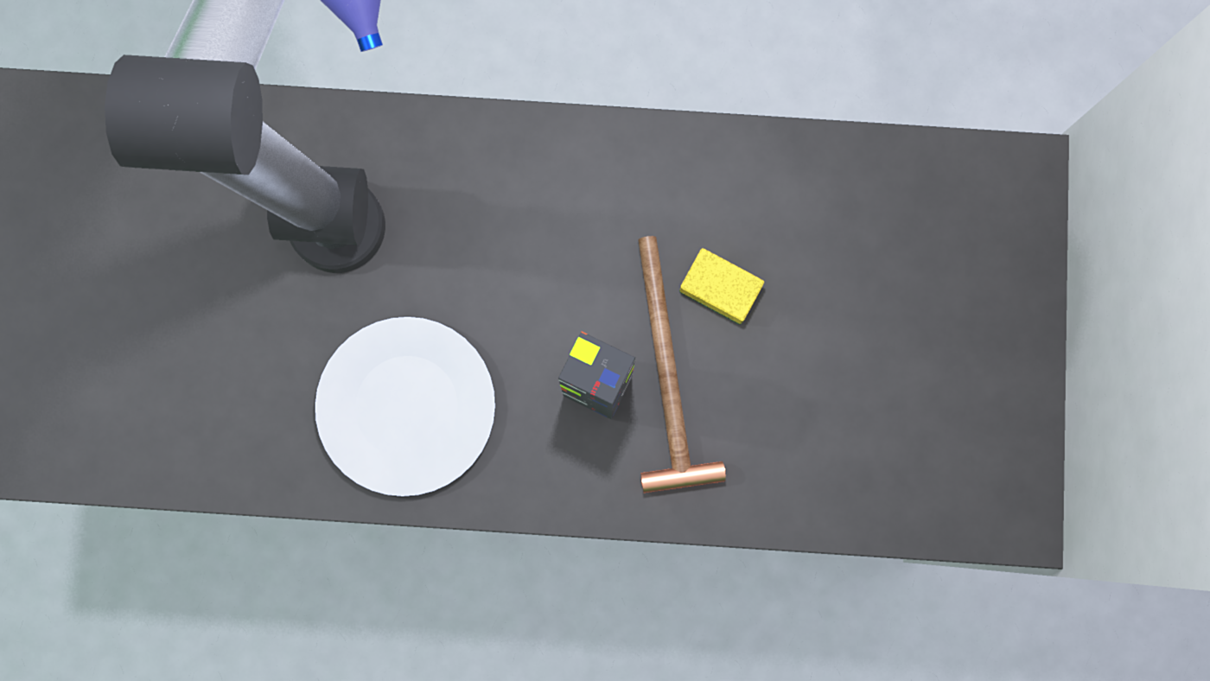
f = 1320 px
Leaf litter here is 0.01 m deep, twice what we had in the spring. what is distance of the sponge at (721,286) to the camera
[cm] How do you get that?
Real span ~ 6.7 cm
Endpoints: (709, 307), (733, 264)
Span in the image = sqrt((733 - 709)**2 + (307 - 264)**2) = 49 px
Distance from the camera = focal length * real span / span in the image = 1320 * 6.7 / 49 = 180.5 cm
